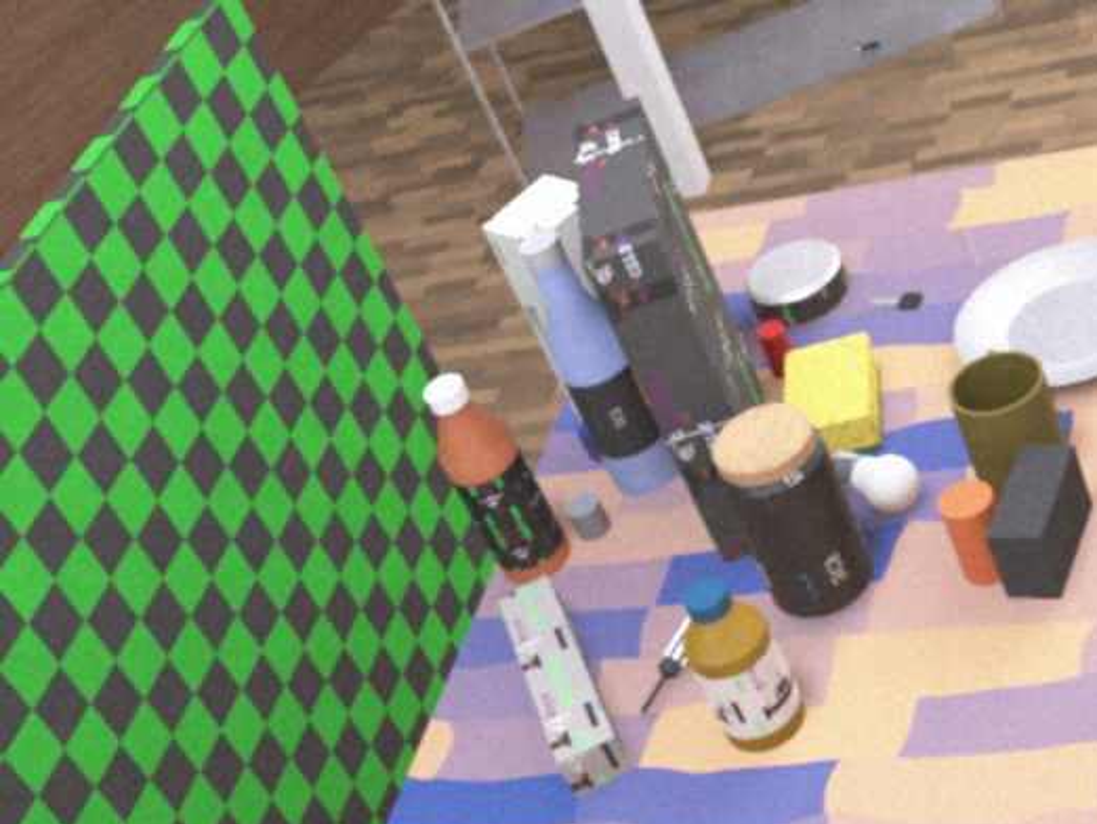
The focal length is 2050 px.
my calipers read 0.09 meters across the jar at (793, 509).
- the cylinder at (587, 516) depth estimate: 1.92 meters
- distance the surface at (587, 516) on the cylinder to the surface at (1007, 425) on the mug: 0.43 meters
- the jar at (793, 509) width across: 0.09 meters
